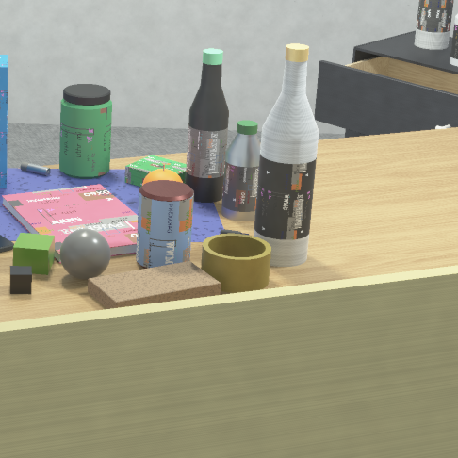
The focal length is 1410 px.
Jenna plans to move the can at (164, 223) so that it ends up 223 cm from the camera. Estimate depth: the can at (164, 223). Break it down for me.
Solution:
True span ≈ 7.2 cm
Edge pixels: (138, 223), (192, 225)
Span in the image = √((192 - 138)² + (225 - 223)²) = 54 px
Depth = focal length · true span / span in the image = 1410 · 7.2 / 54 = 188.0 cm
